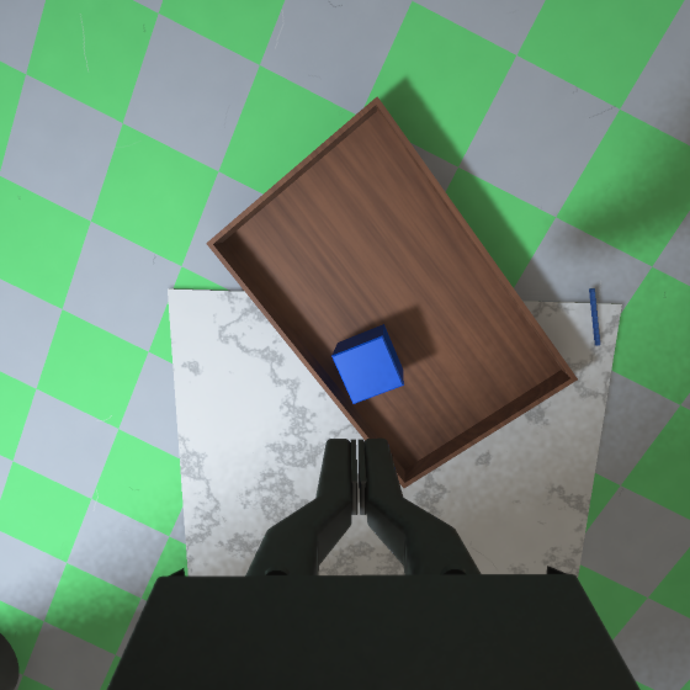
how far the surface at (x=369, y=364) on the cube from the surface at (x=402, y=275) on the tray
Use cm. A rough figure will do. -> 5
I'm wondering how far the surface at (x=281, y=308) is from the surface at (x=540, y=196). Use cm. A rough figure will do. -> 15
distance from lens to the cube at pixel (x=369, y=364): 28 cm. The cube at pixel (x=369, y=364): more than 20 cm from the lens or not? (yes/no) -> Yes.
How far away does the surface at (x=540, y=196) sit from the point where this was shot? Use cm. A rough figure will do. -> 28
